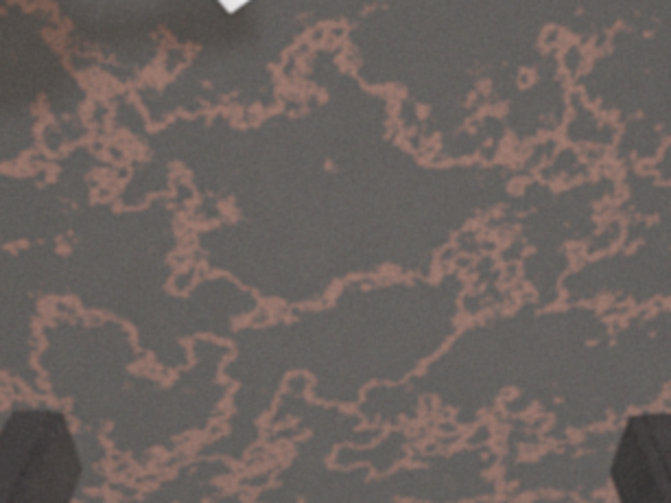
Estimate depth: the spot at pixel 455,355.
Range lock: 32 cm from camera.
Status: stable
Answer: 32 cm
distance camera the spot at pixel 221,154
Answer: Around 24.3 cm
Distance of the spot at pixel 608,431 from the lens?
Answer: Around 37.2 cm
